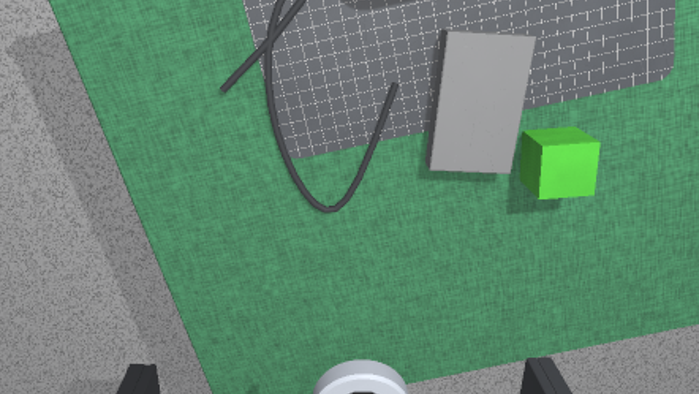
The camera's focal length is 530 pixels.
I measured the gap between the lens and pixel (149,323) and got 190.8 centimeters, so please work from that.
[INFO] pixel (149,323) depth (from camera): 190.8 centimeters
